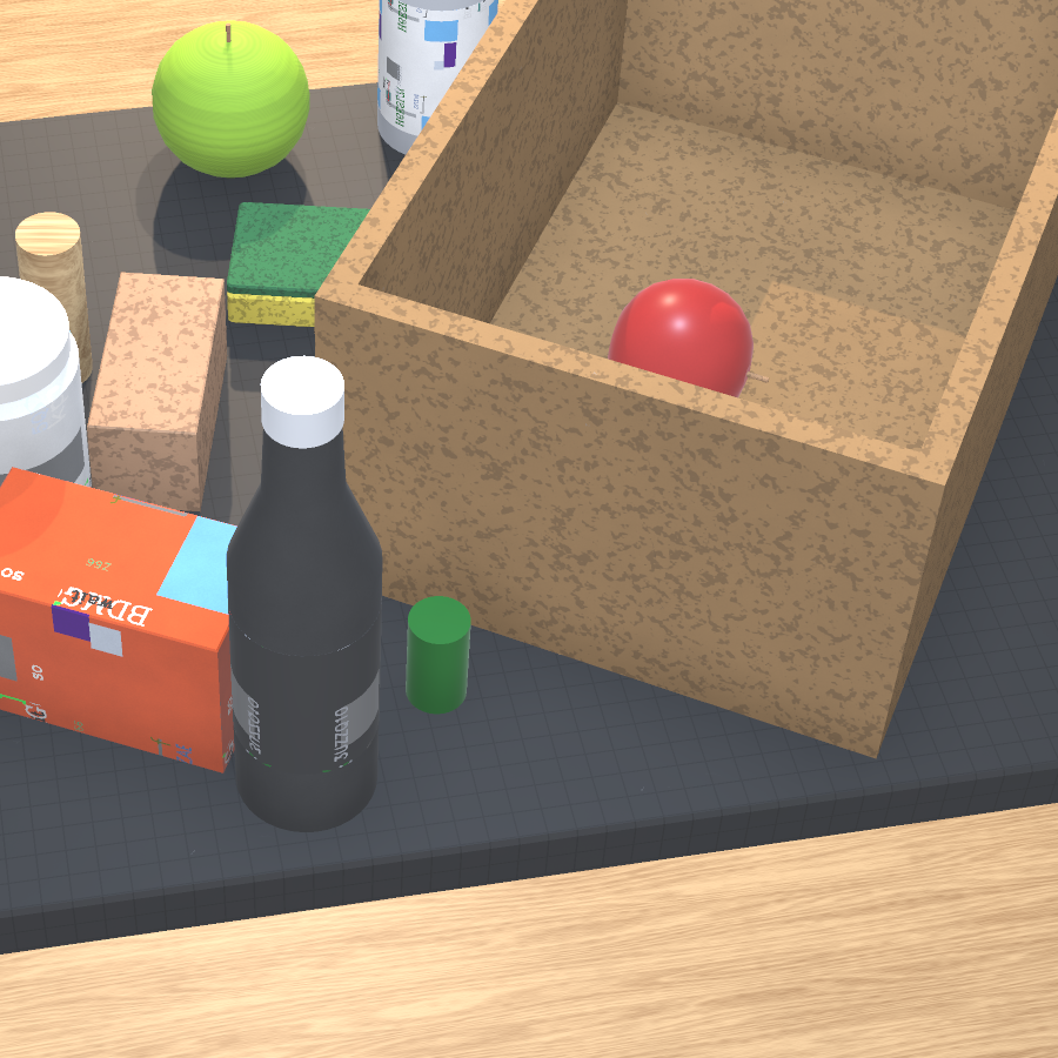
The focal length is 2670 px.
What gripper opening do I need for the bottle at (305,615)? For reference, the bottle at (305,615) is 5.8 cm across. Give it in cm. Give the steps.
Real span ≈ 5.8 cm (given)
No estimate is needed, so the answer is 5.8 cm.
